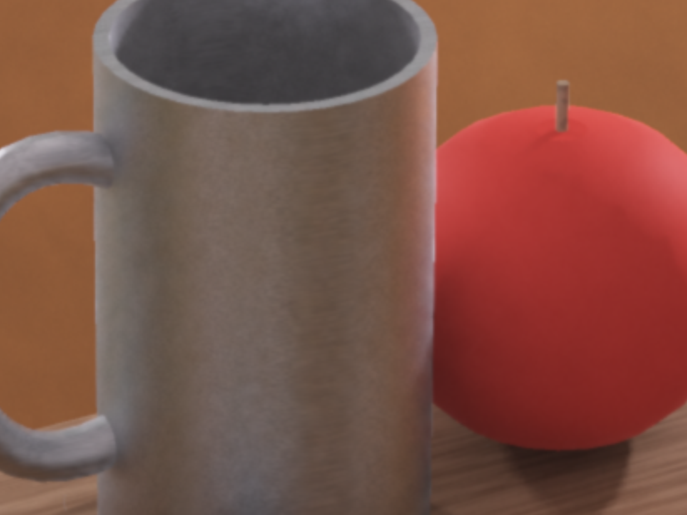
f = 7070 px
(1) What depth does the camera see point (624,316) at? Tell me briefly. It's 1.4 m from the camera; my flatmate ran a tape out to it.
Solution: The depth is 1.4 m.
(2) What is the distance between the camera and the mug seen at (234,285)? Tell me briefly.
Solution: The depth is 1.34 m.
